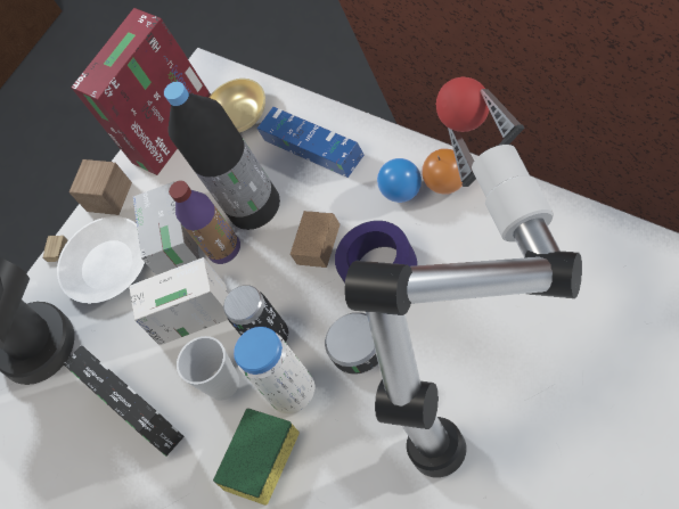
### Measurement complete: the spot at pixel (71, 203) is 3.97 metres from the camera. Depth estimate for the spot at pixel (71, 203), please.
3.97 metres

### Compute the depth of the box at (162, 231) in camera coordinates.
2.54 metres

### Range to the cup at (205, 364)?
2.42 metres

